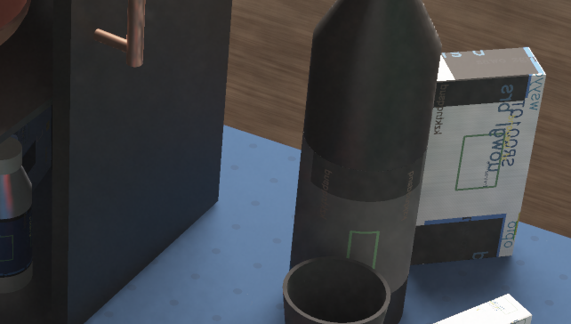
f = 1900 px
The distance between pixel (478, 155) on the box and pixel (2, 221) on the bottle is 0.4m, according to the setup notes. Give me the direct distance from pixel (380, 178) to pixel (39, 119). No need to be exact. It comes to 0.3m.
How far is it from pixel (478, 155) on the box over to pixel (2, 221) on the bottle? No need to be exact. Straight line: 0.4m.
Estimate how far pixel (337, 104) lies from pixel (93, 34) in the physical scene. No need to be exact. Straight line: 0.2m.
